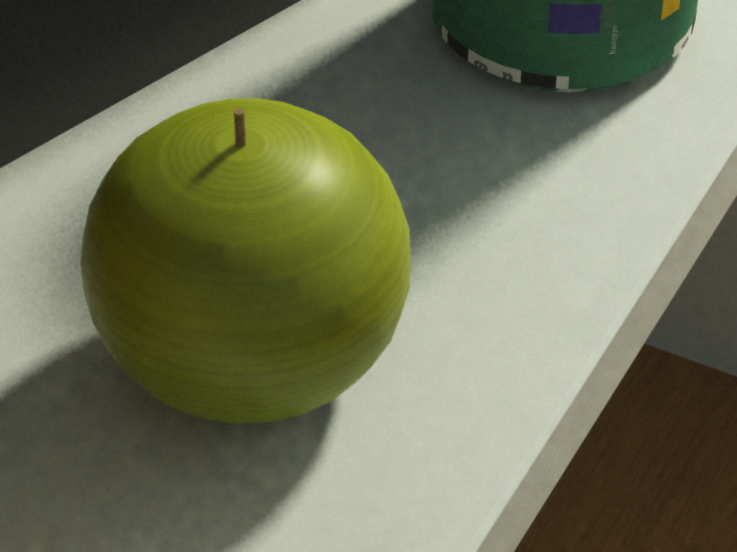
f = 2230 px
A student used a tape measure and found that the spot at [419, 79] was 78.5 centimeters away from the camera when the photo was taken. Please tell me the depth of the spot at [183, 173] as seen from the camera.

About 61.6 centimeters.

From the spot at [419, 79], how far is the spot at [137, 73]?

About 9.8 centimeters.

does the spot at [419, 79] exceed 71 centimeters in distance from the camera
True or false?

True.

